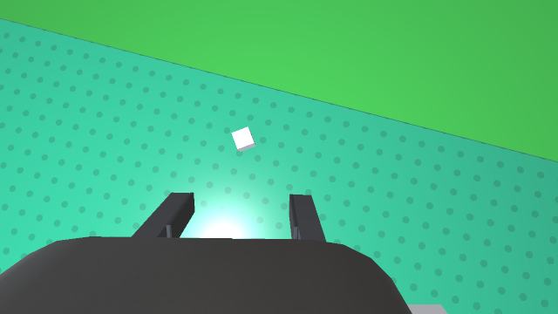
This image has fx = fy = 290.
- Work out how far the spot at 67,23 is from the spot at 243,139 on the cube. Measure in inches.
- 50.8 inches.
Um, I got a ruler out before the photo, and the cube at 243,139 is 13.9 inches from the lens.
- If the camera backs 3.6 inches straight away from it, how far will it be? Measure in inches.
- 17.5 inches.
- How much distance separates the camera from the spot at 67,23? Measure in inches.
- 46 inches.
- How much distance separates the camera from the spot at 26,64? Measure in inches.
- 15.8 inches.
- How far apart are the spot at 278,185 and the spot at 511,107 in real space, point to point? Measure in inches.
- 44.6 inches.
